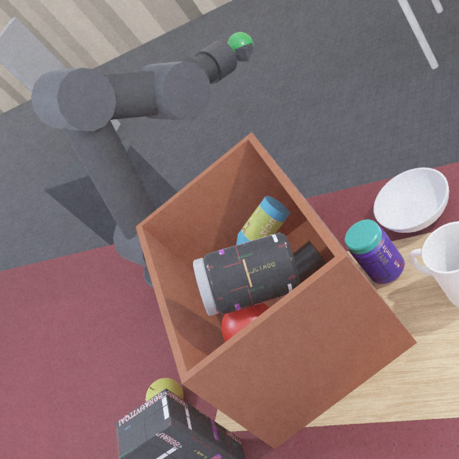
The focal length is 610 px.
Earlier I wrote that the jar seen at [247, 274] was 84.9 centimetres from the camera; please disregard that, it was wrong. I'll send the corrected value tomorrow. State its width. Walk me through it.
Distance from the camera ≈ 82.0 cm
Opposite edges: (238, 245), (255, 304)
Span in pixels = √((255 - 238)² + (304 - 245)²) = 61 px
Actual span = distance from the camera × span in pixels / focal length = 82.0 × 61 / 610 = 8.2 cm
